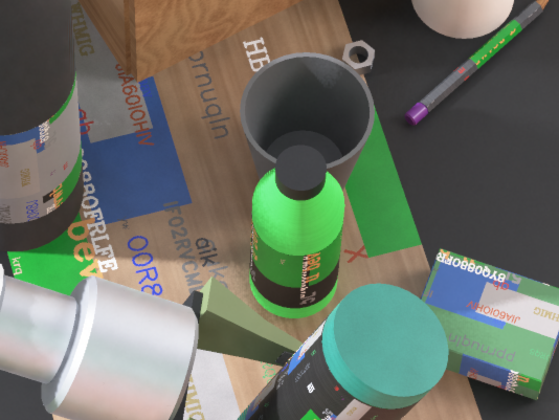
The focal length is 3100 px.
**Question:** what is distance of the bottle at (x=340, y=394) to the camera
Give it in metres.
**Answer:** 1.6 metres.

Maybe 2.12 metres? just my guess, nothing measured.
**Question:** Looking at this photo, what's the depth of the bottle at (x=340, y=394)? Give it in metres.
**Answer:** 1.6 metres.

